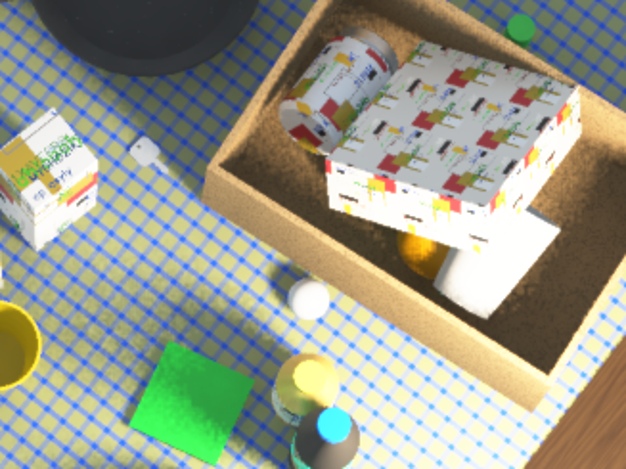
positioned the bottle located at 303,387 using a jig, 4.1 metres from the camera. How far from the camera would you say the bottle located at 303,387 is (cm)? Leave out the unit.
410

